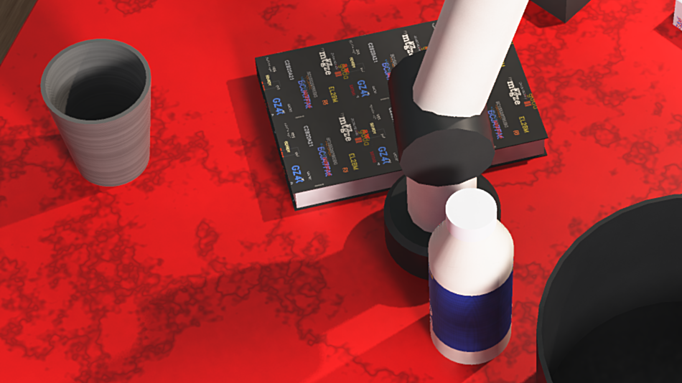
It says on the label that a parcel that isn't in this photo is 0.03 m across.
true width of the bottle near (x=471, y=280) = 0.05 m
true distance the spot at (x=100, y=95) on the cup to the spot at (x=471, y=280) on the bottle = 0.32 m
